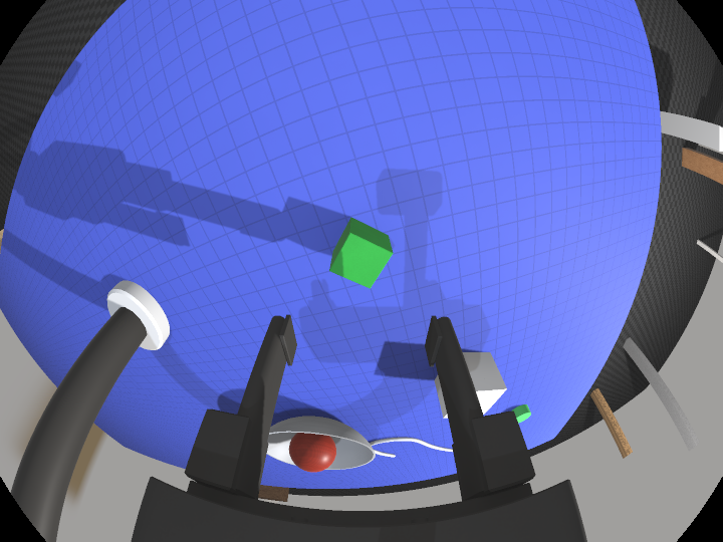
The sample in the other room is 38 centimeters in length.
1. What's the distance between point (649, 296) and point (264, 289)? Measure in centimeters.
266 centimeters
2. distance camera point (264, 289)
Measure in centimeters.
21 centimeters
